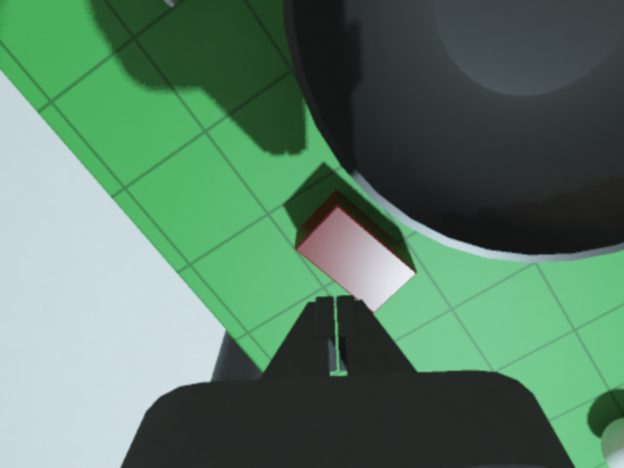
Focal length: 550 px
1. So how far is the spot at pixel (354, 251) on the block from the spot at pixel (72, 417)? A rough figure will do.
139 centimeters
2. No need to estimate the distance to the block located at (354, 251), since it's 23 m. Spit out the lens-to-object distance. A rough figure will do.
That 23 m doesn't fit this picture. I'd estimate 23 centimeters.
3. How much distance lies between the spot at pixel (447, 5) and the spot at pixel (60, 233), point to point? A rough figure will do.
116 centimeters
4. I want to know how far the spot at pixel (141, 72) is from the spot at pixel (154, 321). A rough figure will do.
113 centimeters
